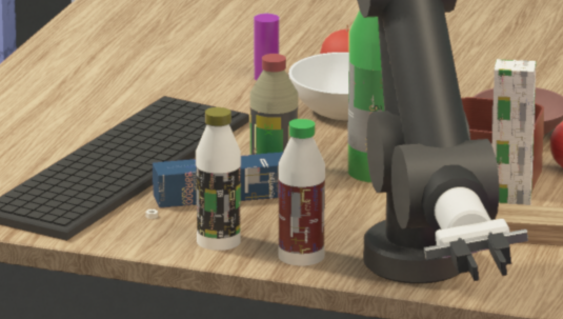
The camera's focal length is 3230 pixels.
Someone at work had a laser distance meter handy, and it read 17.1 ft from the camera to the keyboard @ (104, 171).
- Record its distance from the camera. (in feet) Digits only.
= 17.1
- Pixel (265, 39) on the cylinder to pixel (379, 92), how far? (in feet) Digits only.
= 1.6
